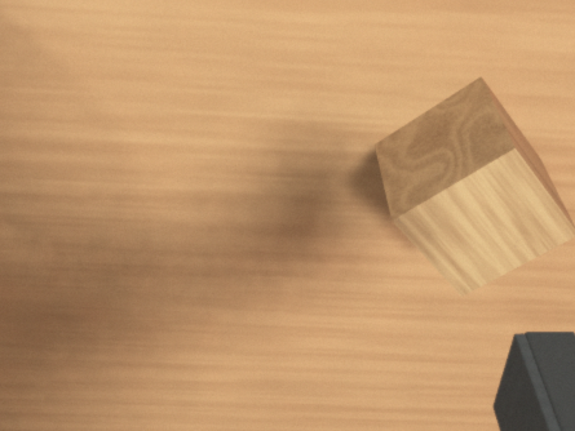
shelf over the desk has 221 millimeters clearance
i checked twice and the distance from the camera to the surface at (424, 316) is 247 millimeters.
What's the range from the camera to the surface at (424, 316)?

247 millimeters

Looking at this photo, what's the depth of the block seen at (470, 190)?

178 millimeters

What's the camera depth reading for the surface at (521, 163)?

174 millimeters

